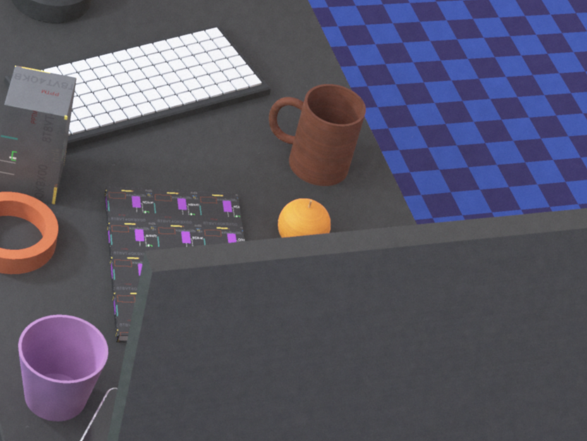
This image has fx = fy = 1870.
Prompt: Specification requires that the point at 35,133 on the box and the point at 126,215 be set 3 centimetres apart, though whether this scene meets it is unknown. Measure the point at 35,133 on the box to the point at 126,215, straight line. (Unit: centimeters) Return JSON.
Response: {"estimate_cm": 15}

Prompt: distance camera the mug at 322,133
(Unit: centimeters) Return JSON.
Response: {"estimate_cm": 217}

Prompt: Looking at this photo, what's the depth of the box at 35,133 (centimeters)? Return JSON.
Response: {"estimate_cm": 205}

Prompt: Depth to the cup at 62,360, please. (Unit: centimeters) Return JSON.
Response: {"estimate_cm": 193}

